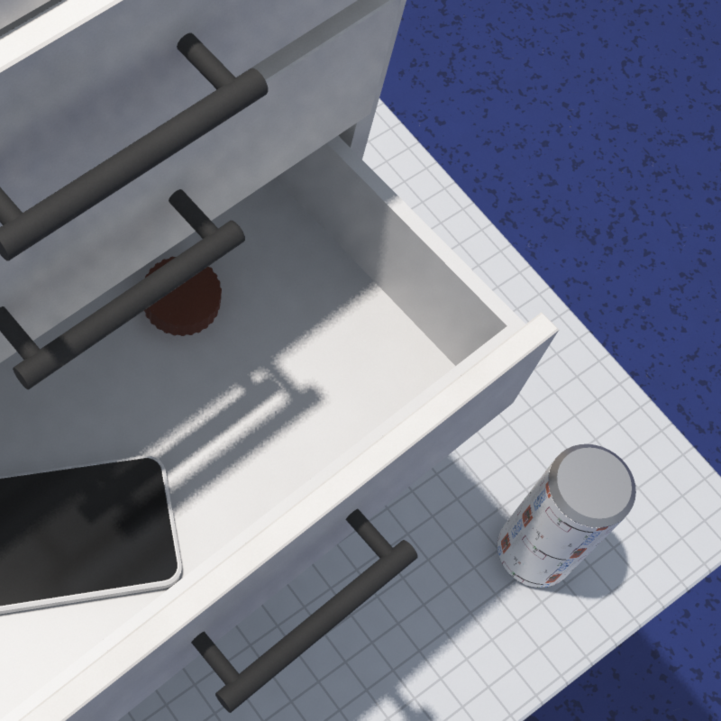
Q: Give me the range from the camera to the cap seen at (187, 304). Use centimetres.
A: 73 centimetres
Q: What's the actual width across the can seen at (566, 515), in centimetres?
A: 5.2 centimetres
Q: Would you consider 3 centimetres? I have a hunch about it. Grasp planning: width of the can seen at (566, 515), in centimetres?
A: 5.2 centimetres
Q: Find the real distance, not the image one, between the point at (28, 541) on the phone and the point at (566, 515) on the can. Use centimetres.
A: 32.8 centimetres
